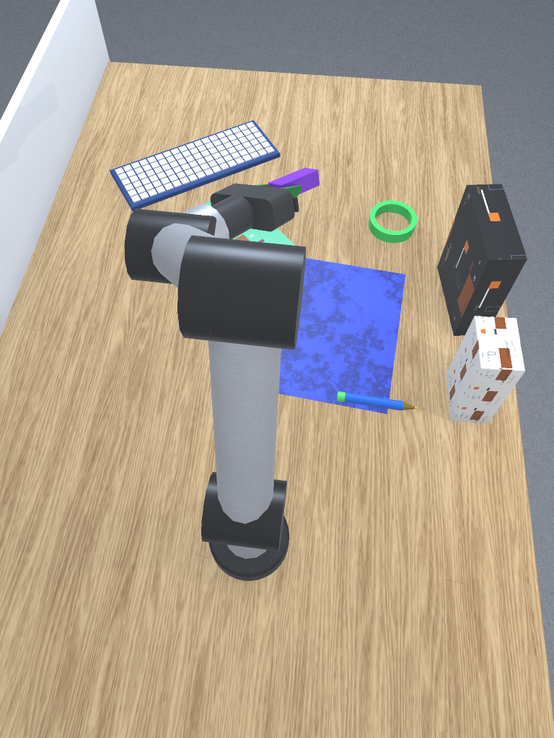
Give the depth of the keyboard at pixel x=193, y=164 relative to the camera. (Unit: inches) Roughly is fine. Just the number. 53
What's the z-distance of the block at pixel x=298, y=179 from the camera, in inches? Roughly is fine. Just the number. 37
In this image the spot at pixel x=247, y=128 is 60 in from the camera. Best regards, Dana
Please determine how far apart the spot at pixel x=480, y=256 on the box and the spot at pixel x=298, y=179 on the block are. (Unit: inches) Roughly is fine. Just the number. 14
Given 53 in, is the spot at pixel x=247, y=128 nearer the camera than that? No
